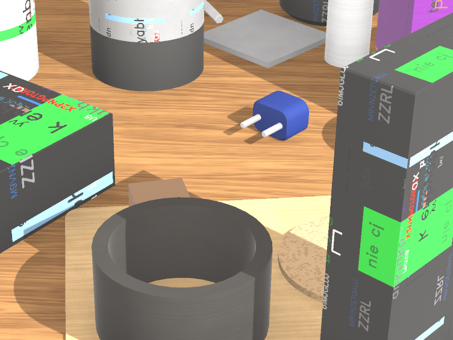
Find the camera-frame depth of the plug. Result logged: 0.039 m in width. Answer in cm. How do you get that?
True span ≈ 3.9 cm (as stated)
Opposite edges: (254, 105), (306, 128)
Span in pixels = sqrt((306 - 254)^2 + (128 - 105)^2) = 57 px
Focal length ≈ 1120 px
Distance = focal length * true span / span in pixels = 1120 * 3.9 / 57 = 76.6 cm
